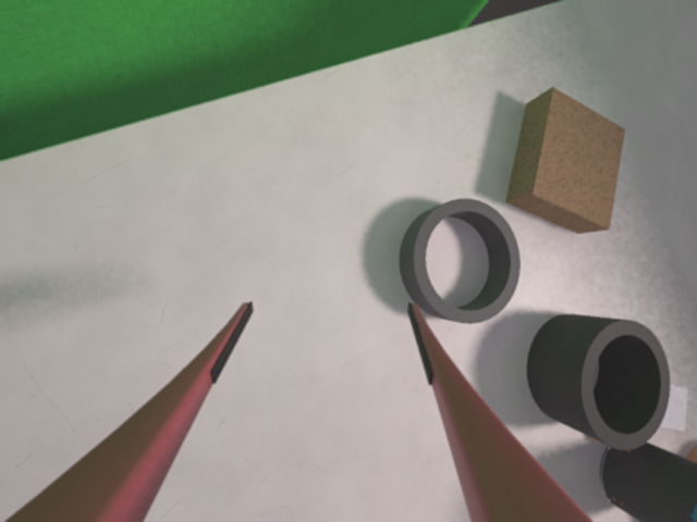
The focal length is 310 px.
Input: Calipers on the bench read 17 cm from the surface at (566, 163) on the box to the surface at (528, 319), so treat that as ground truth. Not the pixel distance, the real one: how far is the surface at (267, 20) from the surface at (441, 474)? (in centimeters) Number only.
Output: 69
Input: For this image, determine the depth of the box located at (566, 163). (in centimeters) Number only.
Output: 32
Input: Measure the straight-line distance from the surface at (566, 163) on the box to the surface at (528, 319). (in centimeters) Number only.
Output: 17
